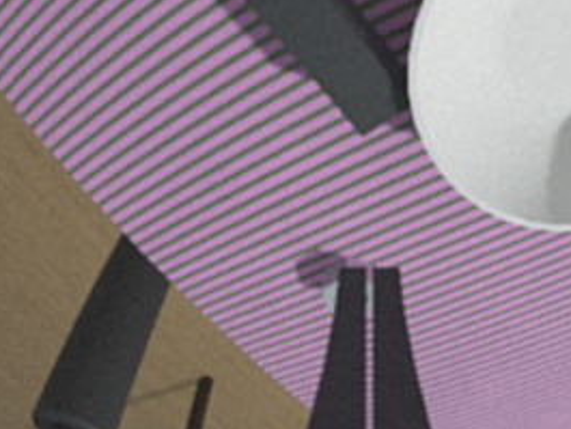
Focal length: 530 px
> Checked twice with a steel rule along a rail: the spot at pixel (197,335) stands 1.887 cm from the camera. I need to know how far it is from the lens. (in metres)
That 1.887 cm doesn't fit this picture. I'd estimate 1.887 meters.
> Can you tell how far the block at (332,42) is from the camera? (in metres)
0.196 meters
